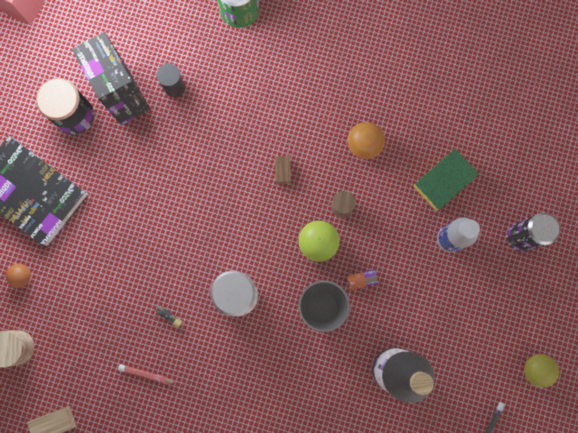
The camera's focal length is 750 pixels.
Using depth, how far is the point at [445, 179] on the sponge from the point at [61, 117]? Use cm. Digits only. 68
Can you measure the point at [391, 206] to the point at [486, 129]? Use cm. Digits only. 23
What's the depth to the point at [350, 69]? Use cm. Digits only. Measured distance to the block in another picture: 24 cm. 141
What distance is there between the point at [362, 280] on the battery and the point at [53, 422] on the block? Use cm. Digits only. 59
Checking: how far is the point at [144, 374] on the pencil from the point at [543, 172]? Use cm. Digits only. 80
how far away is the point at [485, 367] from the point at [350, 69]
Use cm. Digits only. 60
